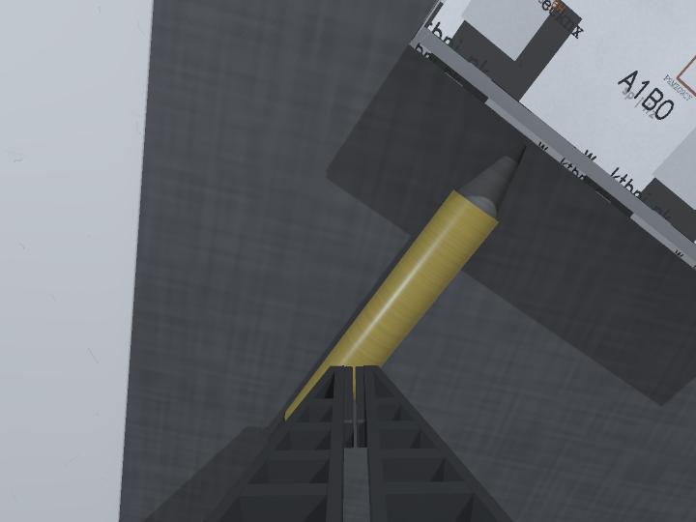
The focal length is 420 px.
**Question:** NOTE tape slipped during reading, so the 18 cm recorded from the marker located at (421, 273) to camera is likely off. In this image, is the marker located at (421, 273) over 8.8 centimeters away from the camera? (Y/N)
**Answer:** Y.

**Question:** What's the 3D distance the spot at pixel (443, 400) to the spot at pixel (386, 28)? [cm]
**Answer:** 14.2 centimeters.

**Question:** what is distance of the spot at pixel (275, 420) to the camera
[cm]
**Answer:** 18.1 centimeters.

